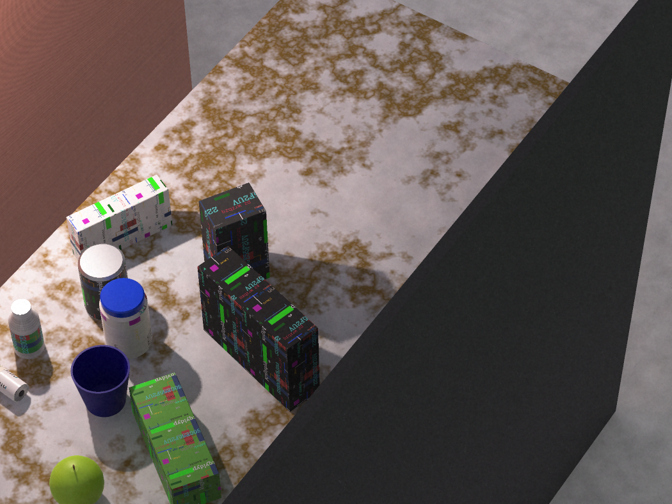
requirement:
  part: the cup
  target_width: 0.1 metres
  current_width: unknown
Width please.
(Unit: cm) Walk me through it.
Distance: about 320.1 cm
Opposite edges: (73, 381), (128, 381)
Apparent span = 128 - 73 = 55 px
Focal length: about 2100 px
Actual span = distance * apparent span / focal length = 320.1 * 55 / 2100 = 8.4 cm
